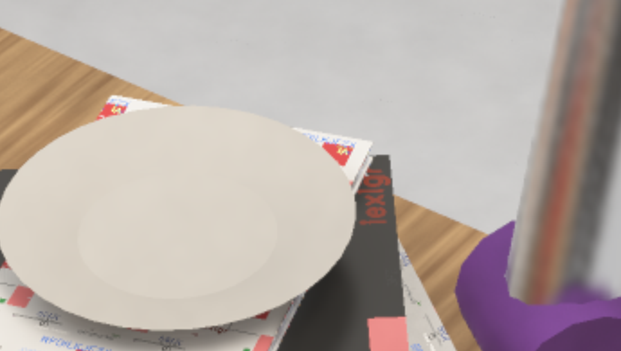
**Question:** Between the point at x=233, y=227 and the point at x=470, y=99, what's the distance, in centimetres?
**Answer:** Approx. 128.6cm.

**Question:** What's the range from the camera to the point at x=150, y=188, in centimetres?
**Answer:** Approx. 122.4cm.

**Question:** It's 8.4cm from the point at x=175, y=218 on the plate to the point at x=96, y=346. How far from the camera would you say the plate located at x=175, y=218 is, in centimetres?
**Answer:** Approx. 120cm.

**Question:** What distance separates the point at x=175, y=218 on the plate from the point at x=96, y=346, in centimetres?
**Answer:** 8.4cm.

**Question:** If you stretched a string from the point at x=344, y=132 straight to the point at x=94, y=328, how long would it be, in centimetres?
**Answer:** Approx. 128.3cm.

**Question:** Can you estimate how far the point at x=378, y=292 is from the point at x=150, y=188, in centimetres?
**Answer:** Approx. 11.5cm.

